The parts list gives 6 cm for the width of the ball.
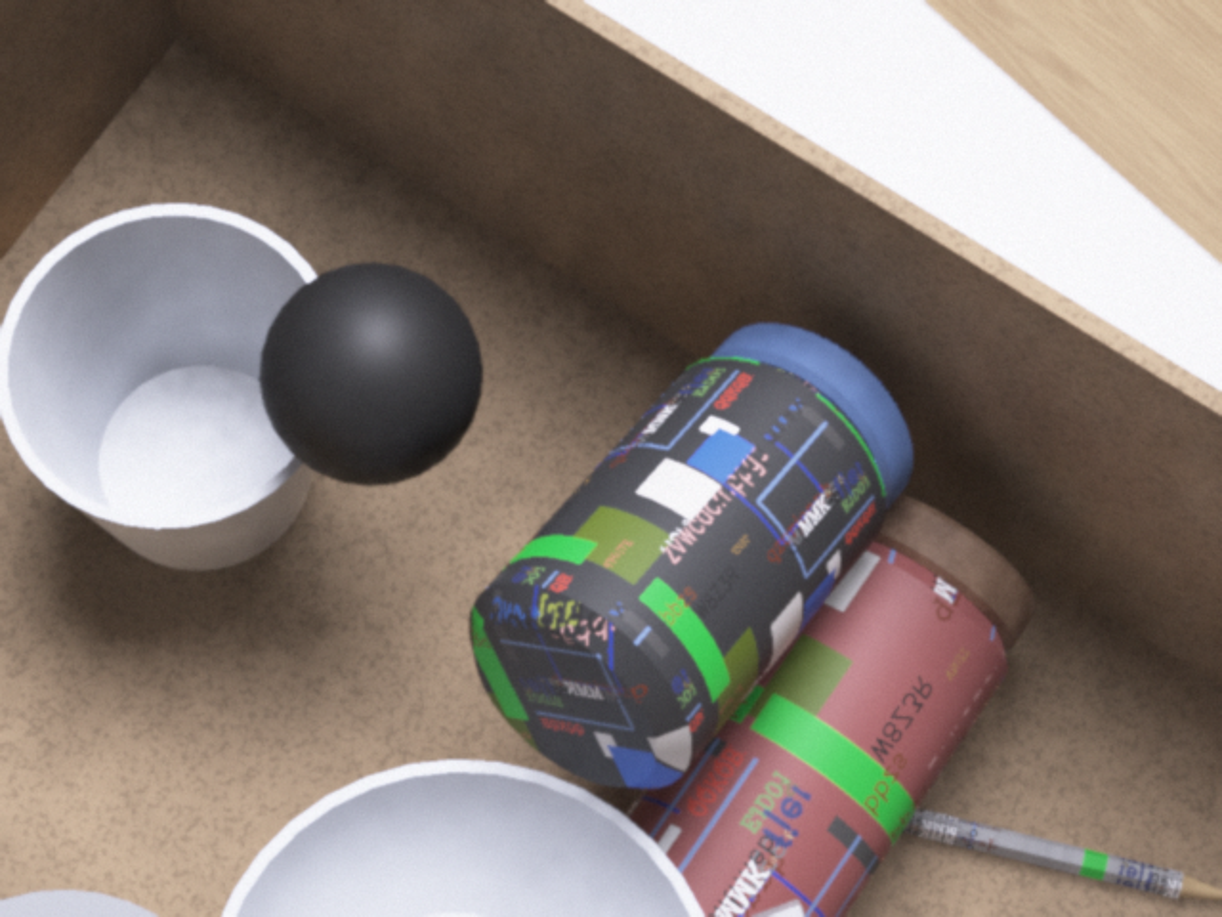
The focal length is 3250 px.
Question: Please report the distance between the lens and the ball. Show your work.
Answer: Real size = 6.0 cm (as stated)
Edge pixels: (260, 374), (482, 374)
Size in pixels = 482 - 260 = 222 px
Distance from the camera = focal length · real size / size in pixels = 3250 · 6.0 / 222 = 87.8 cm
